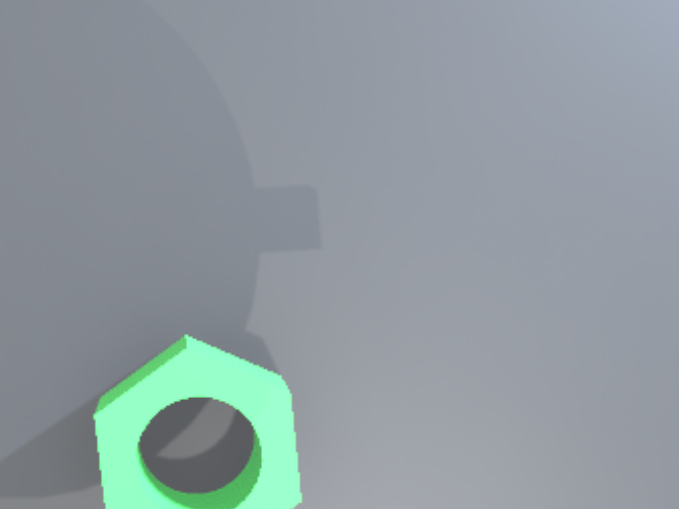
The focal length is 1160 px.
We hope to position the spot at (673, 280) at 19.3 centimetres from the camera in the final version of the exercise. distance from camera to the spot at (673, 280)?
Estimated at 21.8 centimetres.
